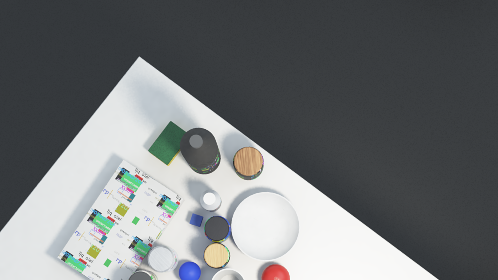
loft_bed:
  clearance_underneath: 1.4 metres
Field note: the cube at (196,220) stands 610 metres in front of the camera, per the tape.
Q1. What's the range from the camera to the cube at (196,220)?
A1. About 2.3 metres, going by the photo. Is 610 metres a typo?

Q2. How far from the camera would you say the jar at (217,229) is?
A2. The camera is 2.22 metres from the jar at (217,229).

